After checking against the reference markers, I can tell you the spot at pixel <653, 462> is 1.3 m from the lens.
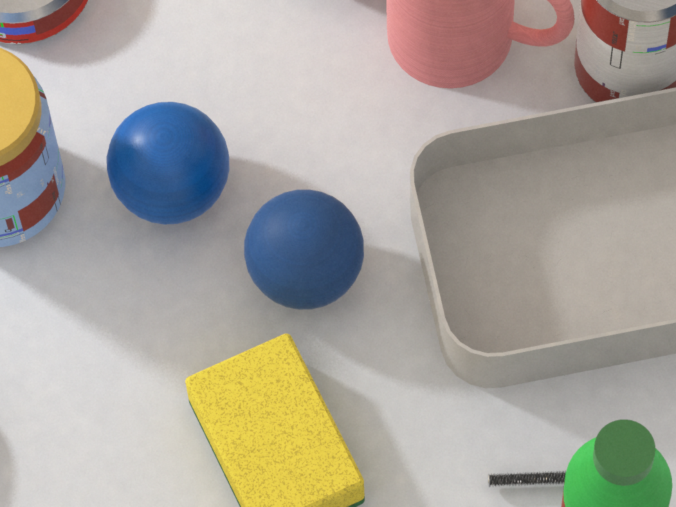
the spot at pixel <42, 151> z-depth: 1.4 m
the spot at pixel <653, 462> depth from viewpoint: 1.3 m
